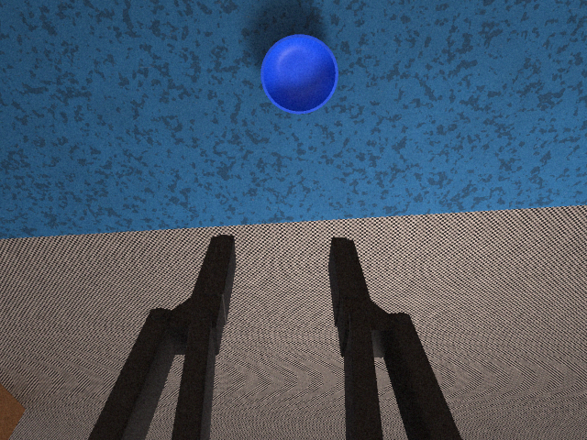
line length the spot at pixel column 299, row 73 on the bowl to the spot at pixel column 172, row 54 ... 14 centimetres
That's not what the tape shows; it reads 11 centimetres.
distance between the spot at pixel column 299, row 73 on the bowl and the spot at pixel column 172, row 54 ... 11 centimetres
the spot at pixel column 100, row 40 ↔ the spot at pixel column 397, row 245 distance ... 97 centimetres
